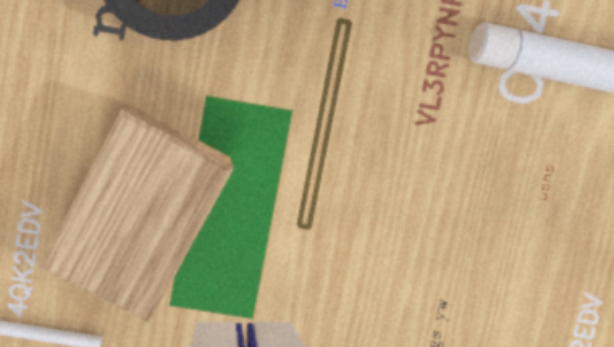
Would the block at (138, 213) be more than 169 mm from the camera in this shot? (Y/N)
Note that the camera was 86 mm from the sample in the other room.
Y
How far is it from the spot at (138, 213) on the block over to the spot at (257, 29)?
72 mm
